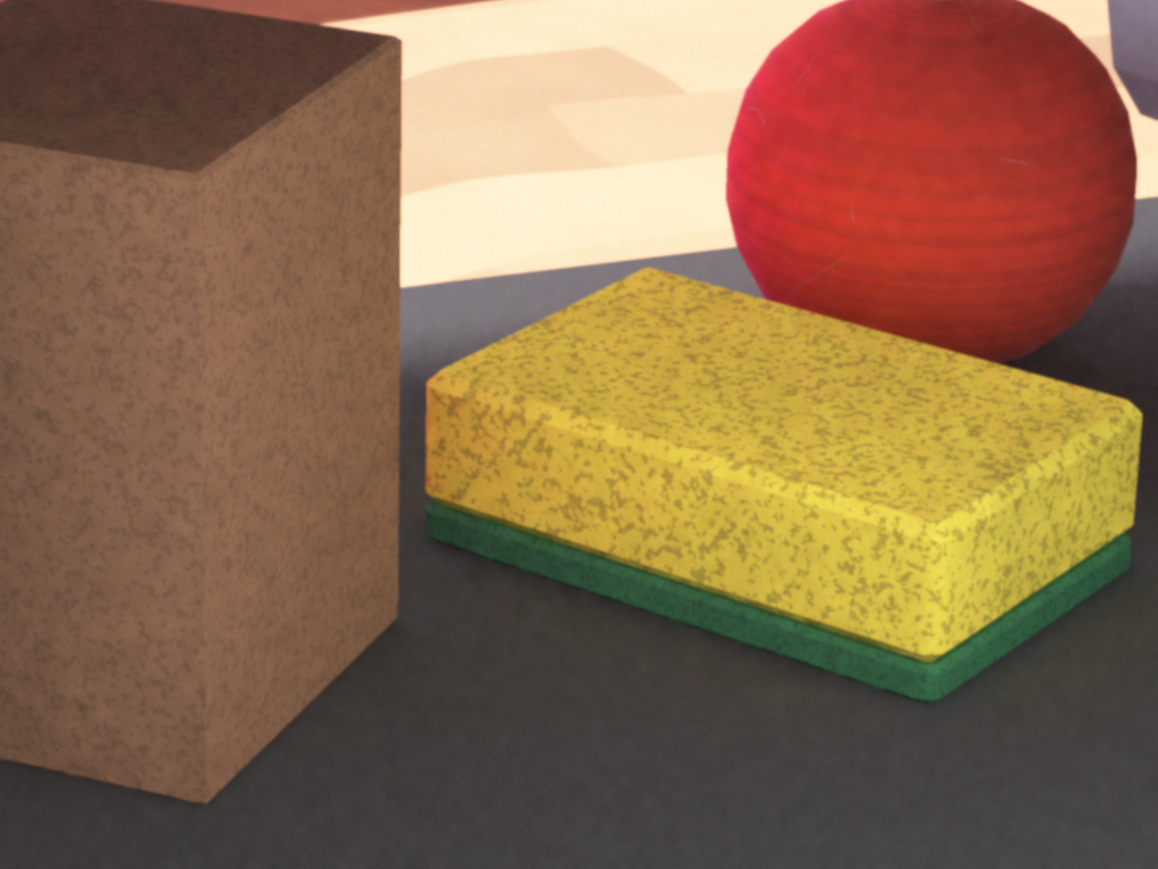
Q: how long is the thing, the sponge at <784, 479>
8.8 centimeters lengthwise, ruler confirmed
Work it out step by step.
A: True span = 8.8 cm, as given
No estimate is needed, so the answer is 8.8 cm.
